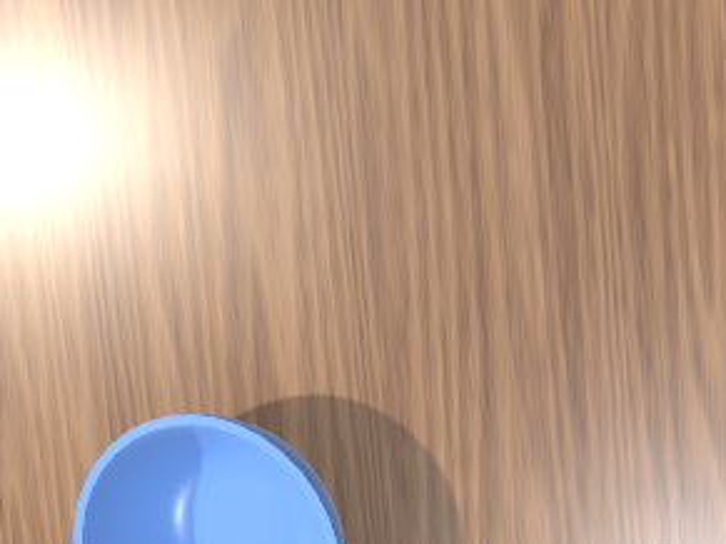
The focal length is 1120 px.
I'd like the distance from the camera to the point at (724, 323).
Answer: 12 in
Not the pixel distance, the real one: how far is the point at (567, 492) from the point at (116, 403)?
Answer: 6 in
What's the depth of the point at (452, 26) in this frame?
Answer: 12.7 in
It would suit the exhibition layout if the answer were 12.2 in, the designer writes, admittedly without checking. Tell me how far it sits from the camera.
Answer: 12.7 in
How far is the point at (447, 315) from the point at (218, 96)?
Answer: 3.9 in
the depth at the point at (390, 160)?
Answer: 13.2 in
